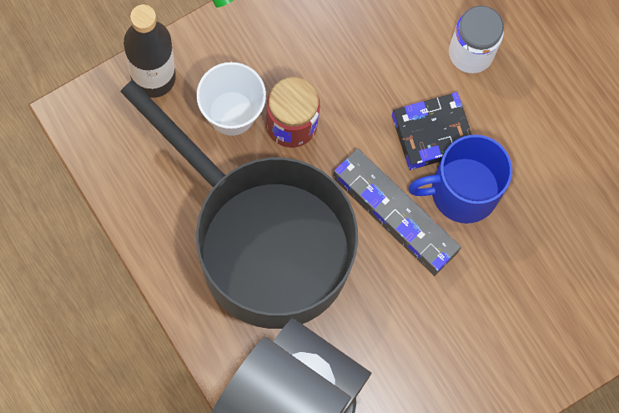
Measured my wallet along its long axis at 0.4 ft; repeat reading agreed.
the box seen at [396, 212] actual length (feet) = 0.6
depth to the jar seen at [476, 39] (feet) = 7
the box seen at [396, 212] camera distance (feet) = 7
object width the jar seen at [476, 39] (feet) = 0.2
